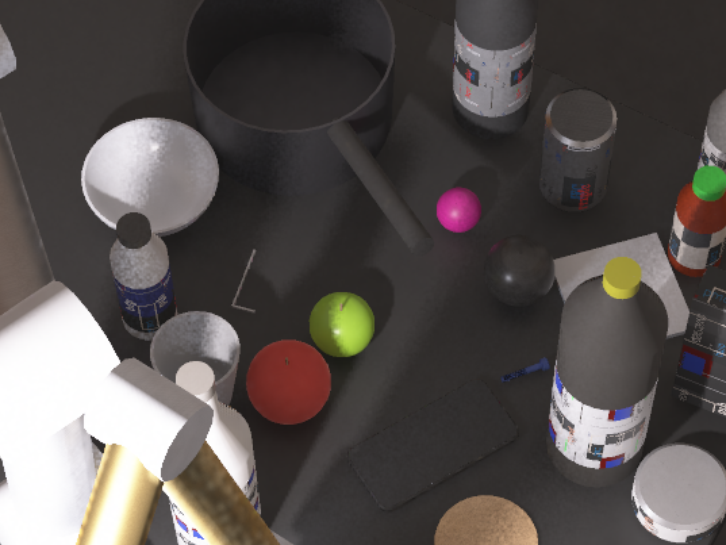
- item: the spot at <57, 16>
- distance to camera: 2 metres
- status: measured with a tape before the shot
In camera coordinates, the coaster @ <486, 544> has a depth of 1.75 metres.
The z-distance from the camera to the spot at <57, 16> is 2 metres.
